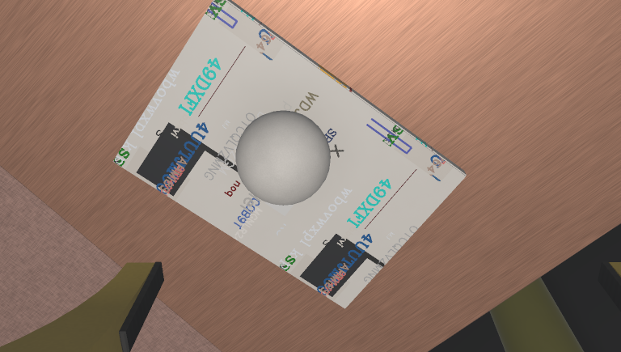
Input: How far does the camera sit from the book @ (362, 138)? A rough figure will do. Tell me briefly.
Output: Estimated at 0.47 m.
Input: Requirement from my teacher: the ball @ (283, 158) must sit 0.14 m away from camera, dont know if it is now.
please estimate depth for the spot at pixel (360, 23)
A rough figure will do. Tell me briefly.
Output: Roughly 0.44 m from the viewpoint.
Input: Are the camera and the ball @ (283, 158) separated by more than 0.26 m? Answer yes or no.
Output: yes
